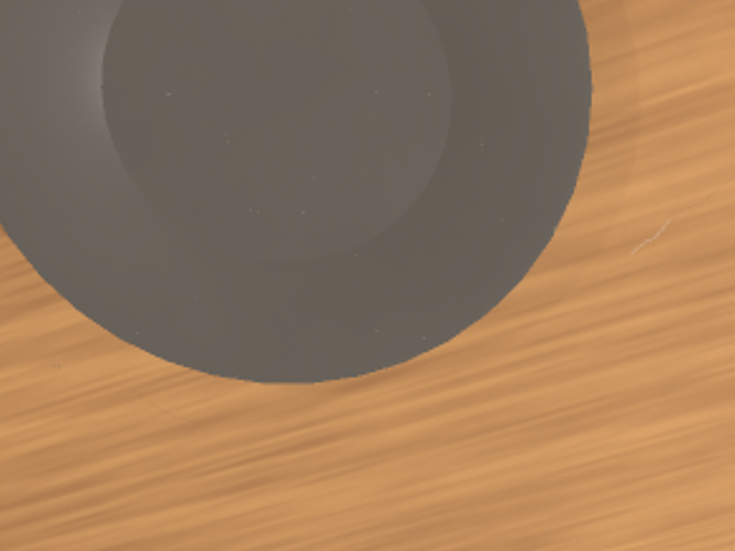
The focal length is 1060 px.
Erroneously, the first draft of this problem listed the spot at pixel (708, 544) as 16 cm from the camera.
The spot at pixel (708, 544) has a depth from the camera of 41.2 cm.
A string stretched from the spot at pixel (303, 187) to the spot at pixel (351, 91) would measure 3.6 cm.
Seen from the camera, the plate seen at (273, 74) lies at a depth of 32.8 cm.
